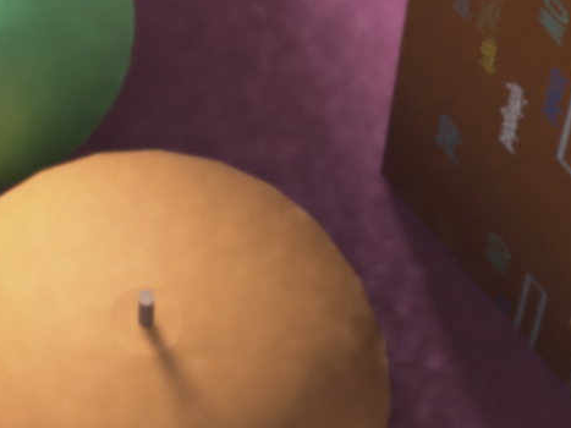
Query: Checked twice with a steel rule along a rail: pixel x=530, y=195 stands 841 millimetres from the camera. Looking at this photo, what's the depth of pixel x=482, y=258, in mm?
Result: 890 millimetres.
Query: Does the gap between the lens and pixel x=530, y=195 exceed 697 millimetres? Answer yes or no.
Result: Yes
